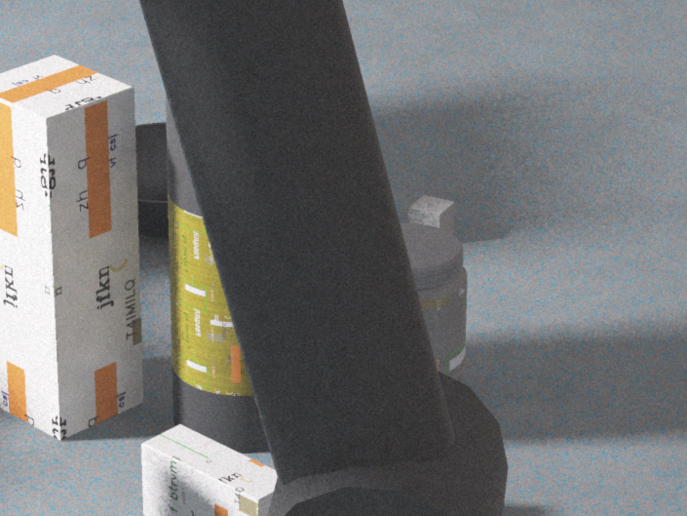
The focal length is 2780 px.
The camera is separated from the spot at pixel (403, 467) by 120 cm.
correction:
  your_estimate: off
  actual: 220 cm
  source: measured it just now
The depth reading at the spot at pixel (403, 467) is 220 cm.
